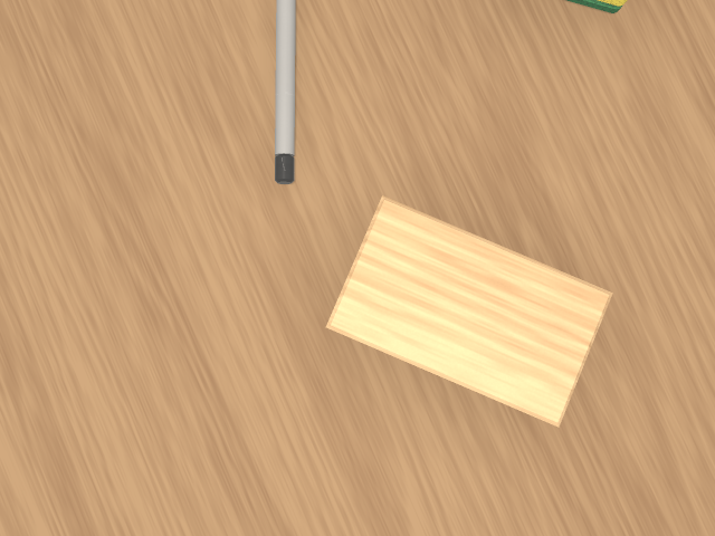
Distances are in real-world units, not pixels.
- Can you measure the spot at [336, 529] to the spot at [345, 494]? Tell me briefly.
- Roughly 14mm in a straight line.
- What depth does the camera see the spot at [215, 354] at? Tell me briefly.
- Looks like 297mm.
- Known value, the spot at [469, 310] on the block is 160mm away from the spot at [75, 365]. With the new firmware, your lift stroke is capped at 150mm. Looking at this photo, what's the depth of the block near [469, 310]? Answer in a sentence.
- It's 265mm away.
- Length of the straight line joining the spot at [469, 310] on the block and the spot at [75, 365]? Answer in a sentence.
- That's given as 160mm.
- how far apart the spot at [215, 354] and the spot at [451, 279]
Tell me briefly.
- 102mm
